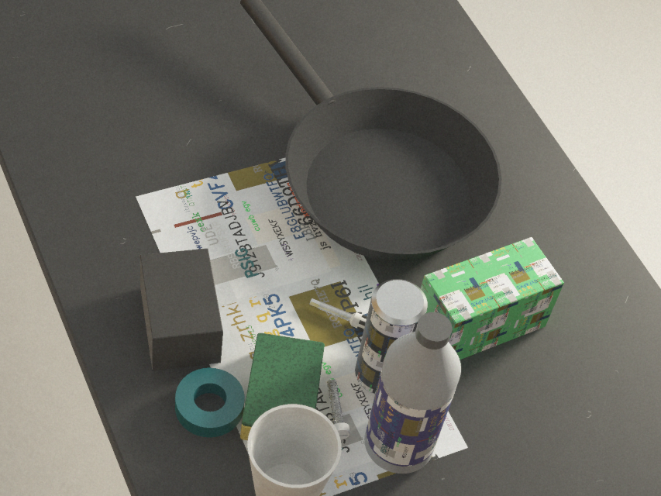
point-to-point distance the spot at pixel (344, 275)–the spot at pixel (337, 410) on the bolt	17 cm.
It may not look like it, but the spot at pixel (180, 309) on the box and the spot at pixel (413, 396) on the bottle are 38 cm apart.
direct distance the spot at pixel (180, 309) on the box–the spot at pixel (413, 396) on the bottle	38 cm.
